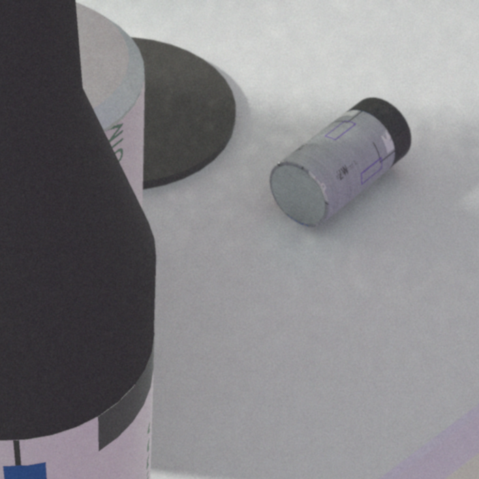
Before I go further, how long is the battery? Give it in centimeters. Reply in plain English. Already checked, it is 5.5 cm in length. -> I'll go with the given 5.5 cm.
